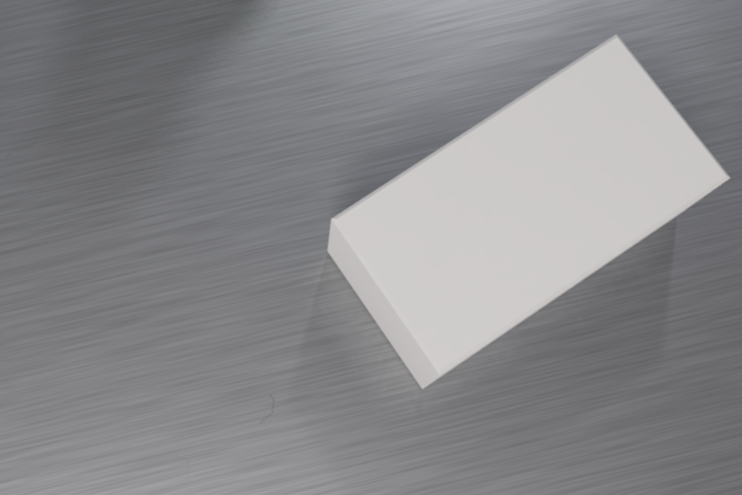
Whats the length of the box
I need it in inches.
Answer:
3.1 in
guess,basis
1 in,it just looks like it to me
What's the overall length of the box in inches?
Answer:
3.1 in
